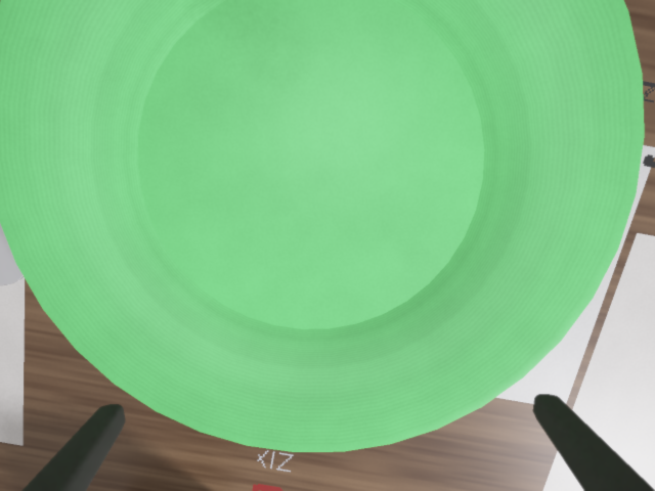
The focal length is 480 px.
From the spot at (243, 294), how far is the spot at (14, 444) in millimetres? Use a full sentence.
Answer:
In the real scene, the spot at (243, 294) and the spot at (14, 444) are separated by 116 mm, point to point.
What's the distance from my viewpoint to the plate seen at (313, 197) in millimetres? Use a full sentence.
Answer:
Seen from the camera, the plate seen at (313, 197) lies at a depth of 158 mm.
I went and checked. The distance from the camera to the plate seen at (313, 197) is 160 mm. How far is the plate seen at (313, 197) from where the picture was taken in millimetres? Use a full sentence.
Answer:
The distance from the camera to the plate seen at (313, 197) is 160 mm.
